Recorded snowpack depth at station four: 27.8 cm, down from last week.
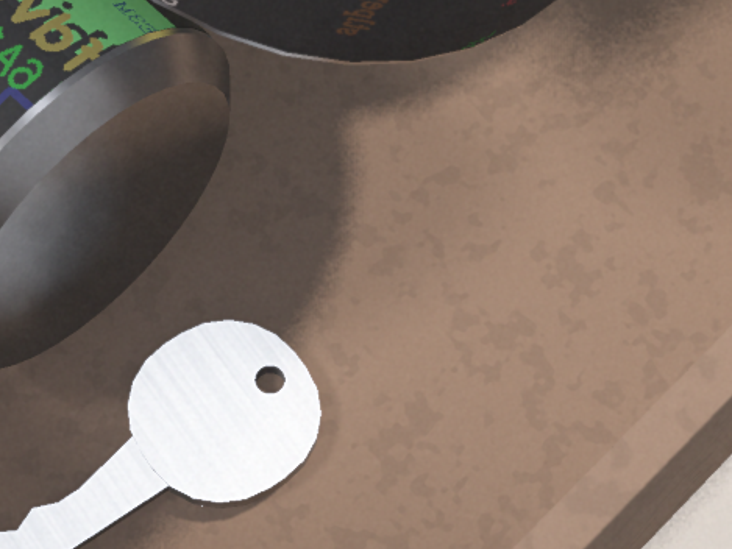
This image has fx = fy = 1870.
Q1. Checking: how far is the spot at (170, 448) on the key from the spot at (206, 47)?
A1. The spot at (170, 448) on the key and the spot at (206, 47) are 5.3 cm apart.

